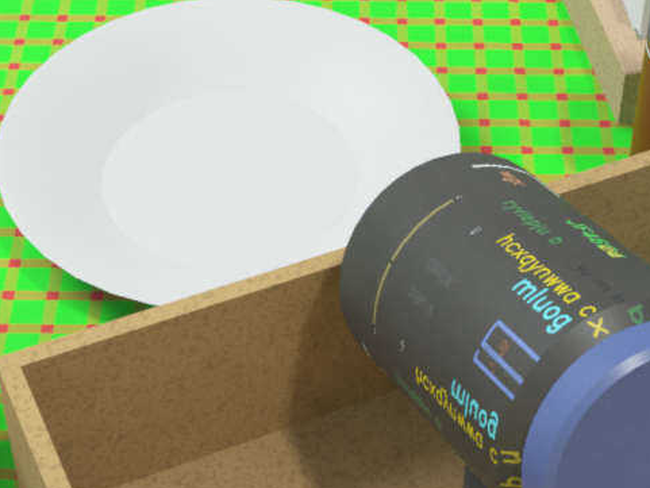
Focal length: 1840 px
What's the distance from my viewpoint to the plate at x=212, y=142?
28.7 inches

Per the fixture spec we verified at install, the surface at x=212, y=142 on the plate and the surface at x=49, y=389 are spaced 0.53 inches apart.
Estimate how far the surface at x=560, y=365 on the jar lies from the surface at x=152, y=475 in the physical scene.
7.8 inches

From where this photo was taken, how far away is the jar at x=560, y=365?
18.1 inches

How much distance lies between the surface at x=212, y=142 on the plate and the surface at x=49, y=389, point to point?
I think there's been a mix-up: it looks like 7.4 inches, not 0.53 inches.

